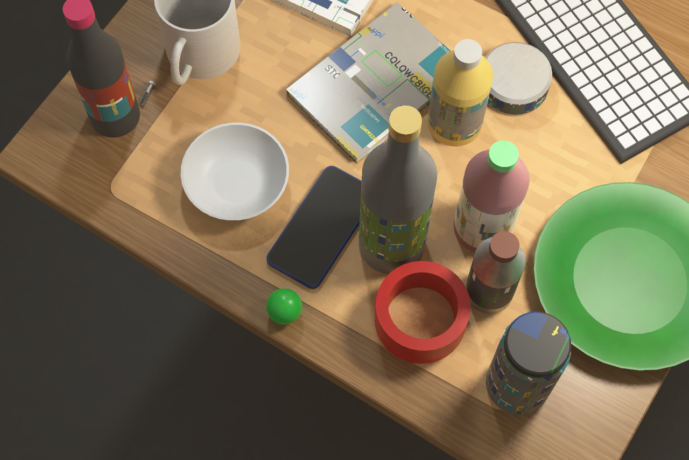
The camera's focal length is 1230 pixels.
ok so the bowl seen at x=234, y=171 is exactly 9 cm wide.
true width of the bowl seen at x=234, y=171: 9 cm
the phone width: 5 cm
